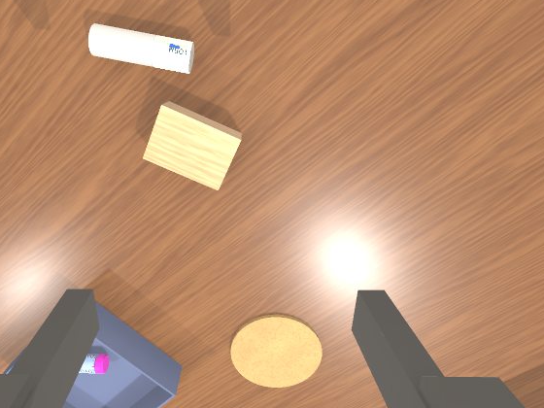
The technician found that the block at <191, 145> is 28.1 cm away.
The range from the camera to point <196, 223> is 33.7 cm.
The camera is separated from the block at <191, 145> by 28.1 cm.
